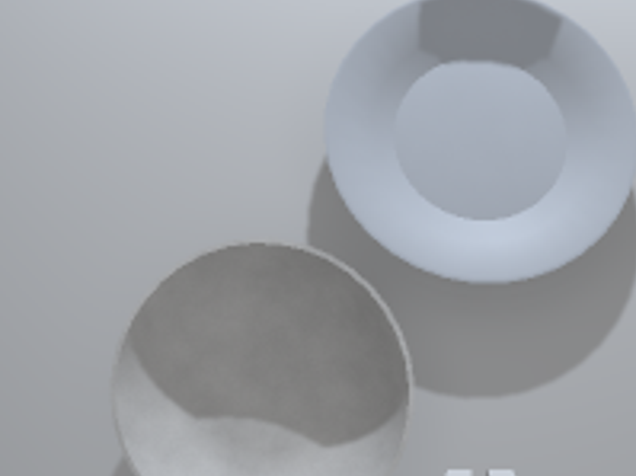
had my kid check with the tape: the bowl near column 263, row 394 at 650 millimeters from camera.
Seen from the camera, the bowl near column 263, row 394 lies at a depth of 650 millimeters.
